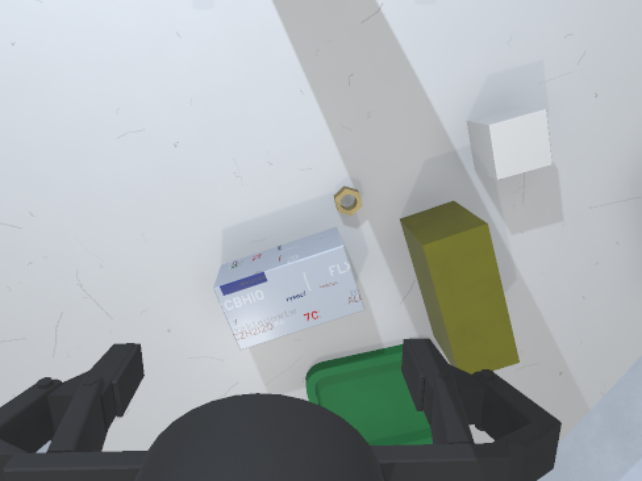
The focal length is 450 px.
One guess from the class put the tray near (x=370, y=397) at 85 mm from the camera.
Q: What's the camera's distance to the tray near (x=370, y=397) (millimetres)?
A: About 413 mm.
